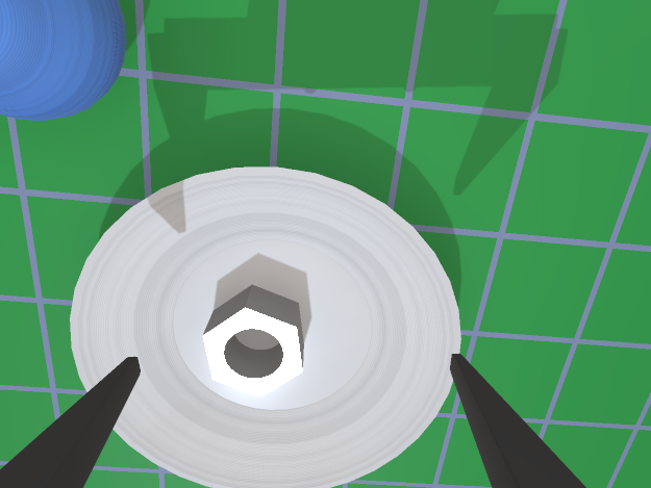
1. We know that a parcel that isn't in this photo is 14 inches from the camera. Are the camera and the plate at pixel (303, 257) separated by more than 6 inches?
Yep.
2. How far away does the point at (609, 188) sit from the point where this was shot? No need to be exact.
7 inches.
